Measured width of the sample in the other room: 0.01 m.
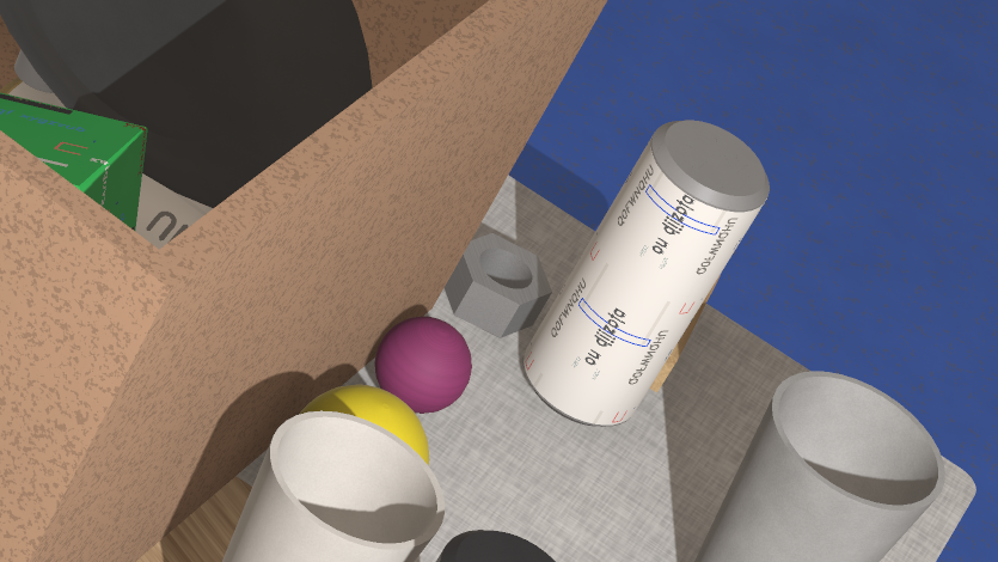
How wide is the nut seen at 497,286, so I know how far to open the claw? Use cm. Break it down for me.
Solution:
Depth ≈ 190.9 cm
Opposite edges: (457, 265), (542, 309)
Size in the image = √((542 - 457)² + (309 - 265)²) = 96 px
Focal length ≈ 4500 px
Real size = depth · size in the image / focal length = 190.9 · 96 / 4500 = 4.1 cm
